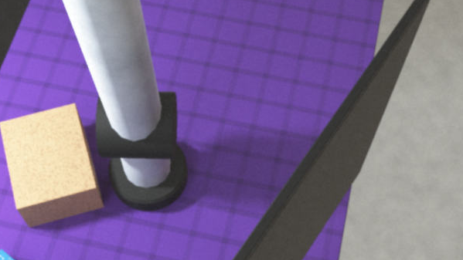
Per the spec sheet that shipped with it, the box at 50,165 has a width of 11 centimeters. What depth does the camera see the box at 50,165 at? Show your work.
Real size = 11.0 cm (from the question)
Edges: (10, 175), (90, 155)
Size in pixels = √((90 − 10)² + (175 − 155)²) = 82 px
Focal length ≈ 710 px
Depth = focal length × real size ÷ size in pixels = 710 × 11.0 ÷ 82 = 95.2 cm
